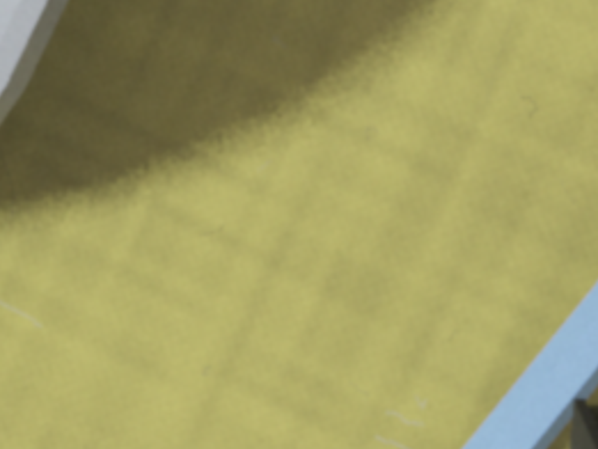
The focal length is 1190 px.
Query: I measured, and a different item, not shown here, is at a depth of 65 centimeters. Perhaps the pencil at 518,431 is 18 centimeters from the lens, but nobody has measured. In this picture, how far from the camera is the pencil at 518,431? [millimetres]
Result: Roughly 171 millimetres
